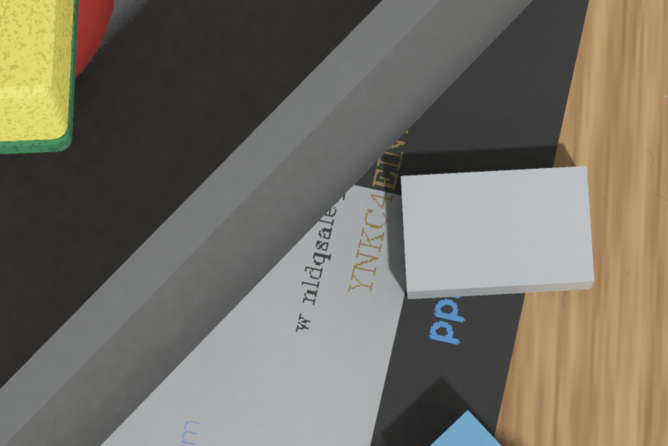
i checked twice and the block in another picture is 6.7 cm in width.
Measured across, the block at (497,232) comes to 4 cm.
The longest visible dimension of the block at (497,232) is 5 cm.
